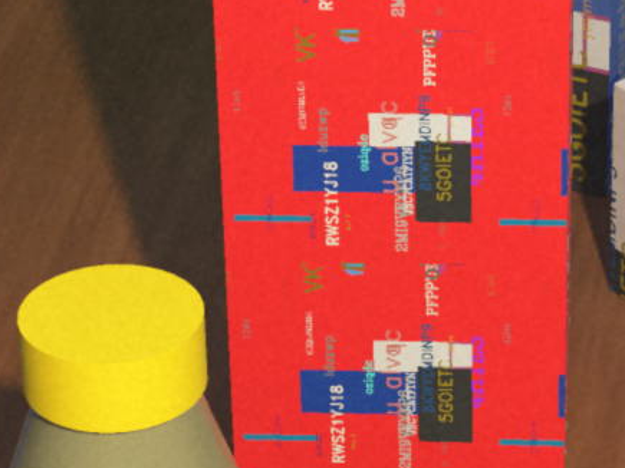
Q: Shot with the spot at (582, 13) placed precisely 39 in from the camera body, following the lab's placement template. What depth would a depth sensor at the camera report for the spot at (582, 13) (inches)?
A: 39 in.
